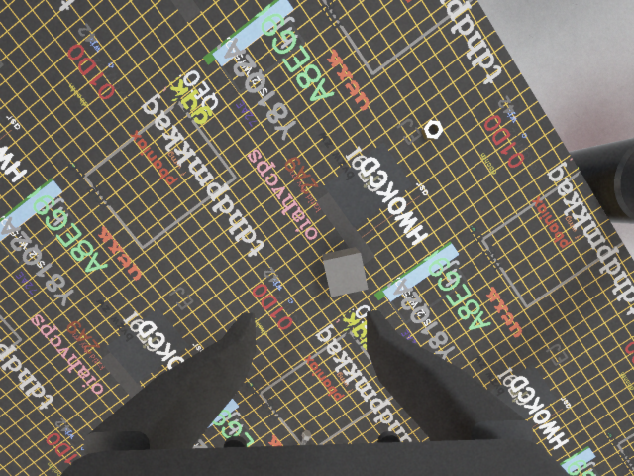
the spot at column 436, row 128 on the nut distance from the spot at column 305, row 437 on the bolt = 35.8 cm
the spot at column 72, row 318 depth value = 30.5 cm
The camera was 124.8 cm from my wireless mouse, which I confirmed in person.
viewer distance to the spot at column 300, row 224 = 29.5 cm
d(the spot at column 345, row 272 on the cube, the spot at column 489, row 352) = 19.7 cm
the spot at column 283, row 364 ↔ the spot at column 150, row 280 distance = 17.1 cm
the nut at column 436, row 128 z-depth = 28.2 cm
